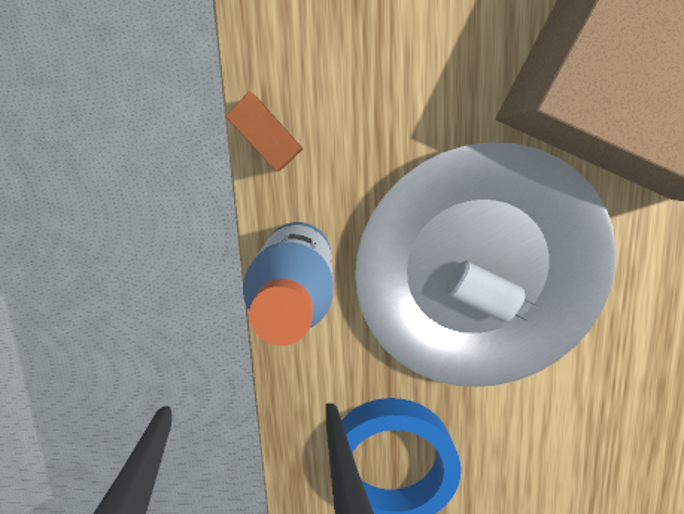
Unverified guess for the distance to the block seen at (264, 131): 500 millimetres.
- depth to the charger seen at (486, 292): 310 millimetres.
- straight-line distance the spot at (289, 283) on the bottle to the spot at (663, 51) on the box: 233 millimetres.
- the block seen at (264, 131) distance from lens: 271 millimetres.
